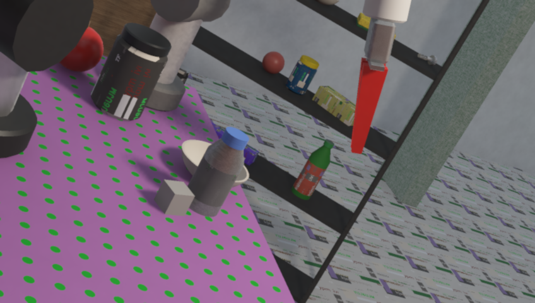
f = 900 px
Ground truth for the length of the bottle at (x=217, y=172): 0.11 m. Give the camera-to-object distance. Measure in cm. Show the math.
Physical span ≈ 11.0 cm (given)
Opposite edges: (195, 212), (239, 130)
Apparent span = √((239 - 195)² + (212 - 130)²) = 93 px
Depth = focal length · physical span / apparent span = 900 · 11.0 / 93 = 106.5 cm
